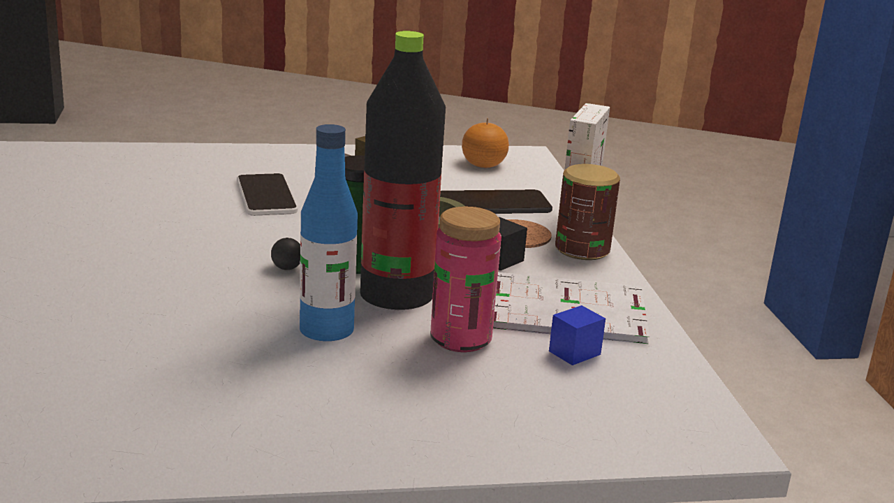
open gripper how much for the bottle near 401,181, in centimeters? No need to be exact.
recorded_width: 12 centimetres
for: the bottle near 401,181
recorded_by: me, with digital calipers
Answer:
12 centimetres
